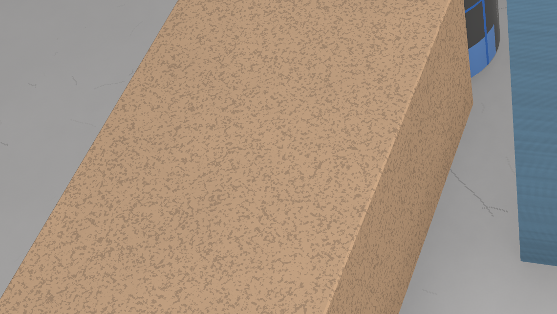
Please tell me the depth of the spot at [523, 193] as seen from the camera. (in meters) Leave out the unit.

0.467

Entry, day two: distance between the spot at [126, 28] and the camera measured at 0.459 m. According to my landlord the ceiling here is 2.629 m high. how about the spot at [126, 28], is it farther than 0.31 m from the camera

Yes

